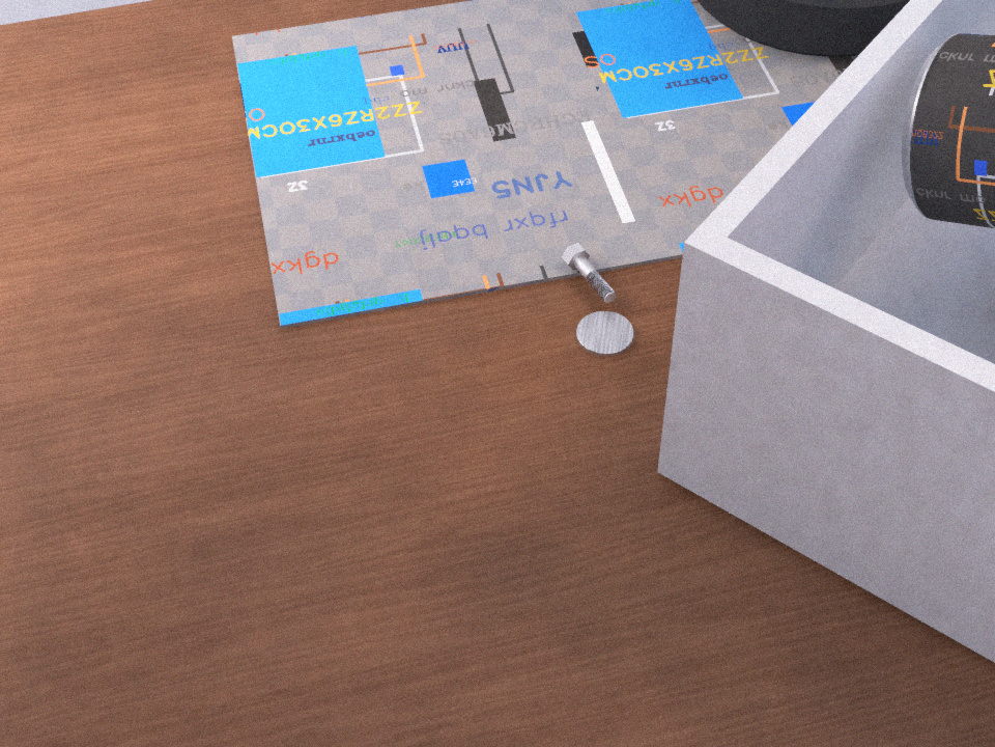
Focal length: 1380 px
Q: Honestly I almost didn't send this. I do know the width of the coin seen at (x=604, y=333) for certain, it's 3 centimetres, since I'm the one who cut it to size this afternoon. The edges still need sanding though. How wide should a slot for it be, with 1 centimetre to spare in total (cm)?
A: 4 centimetres
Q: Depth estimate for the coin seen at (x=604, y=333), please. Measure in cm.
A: 73 centimetres
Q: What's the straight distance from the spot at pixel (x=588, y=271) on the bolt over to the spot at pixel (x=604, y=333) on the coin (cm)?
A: 4 centimetres
